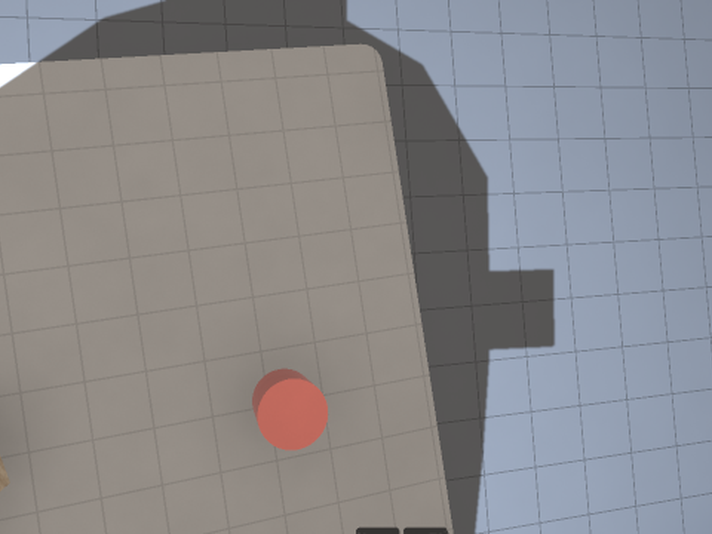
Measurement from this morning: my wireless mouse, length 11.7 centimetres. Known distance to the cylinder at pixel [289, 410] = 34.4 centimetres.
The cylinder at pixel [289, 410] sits 34.4 centimetres from the camera.
